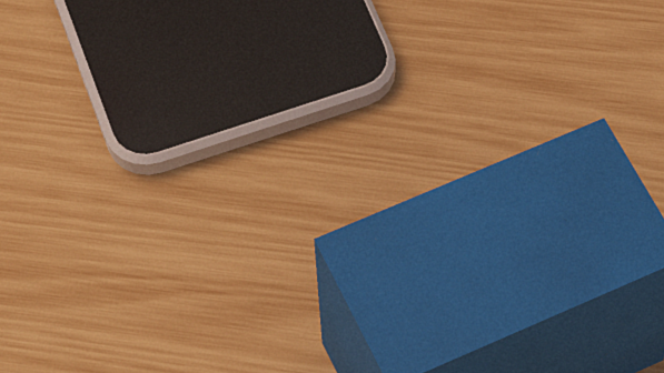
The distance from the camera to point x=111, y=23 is 566 millimeters.
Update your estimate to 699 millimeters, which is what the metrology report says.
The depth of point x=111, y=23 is 699 millimeters.
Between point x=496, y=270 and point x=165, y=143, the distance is 128 millimeters.
